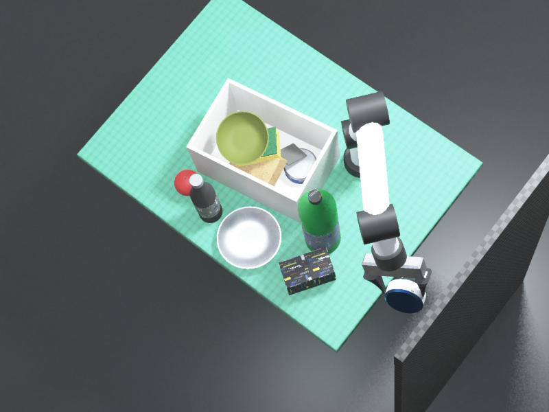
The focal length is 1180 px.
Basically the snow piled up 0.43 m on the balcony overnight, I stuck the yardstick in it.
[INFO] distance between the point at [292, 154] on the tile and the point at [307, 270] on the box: 0.3 m
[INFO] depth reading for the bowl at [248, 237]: 2.9 m
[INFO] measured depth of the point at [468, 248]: 3.6 m
